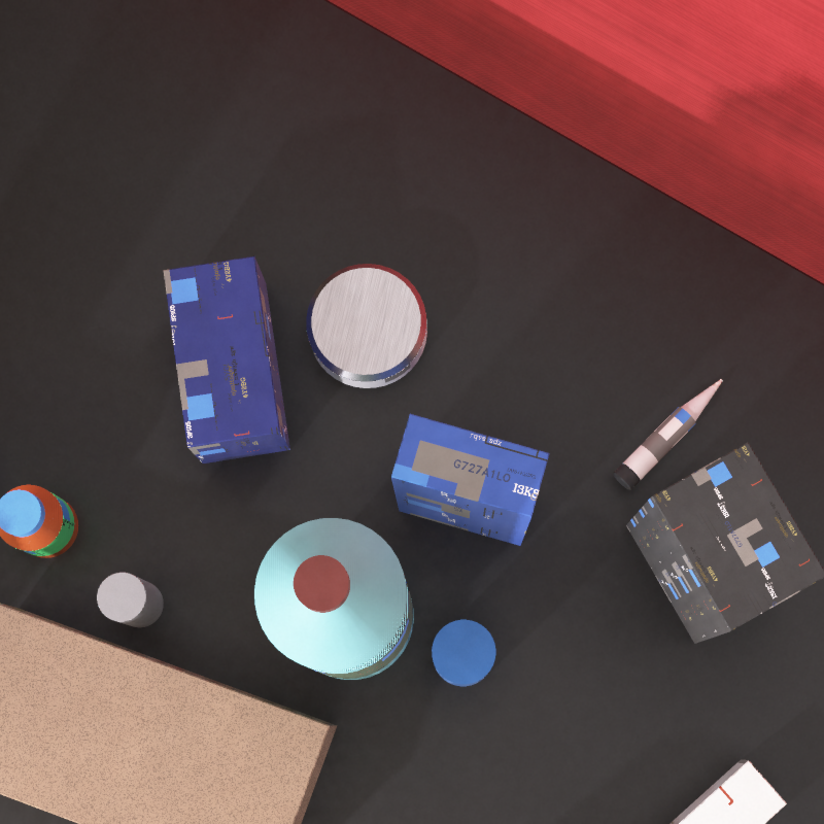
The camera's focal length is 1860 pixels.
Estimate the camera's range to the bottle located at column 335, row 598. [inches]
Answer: 39.3 inches
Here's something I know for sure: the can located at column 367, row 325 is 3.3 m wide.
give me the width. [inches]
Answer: About 3.3 inches, going by the photo. Is 3.3 m a typo?
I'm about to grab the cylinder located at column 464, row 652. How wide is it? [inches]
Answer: 1.6 inches
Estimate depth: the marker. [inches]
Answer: 51.6 inches
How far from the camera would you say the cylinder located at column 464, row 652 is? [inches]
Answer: 48.7 inches
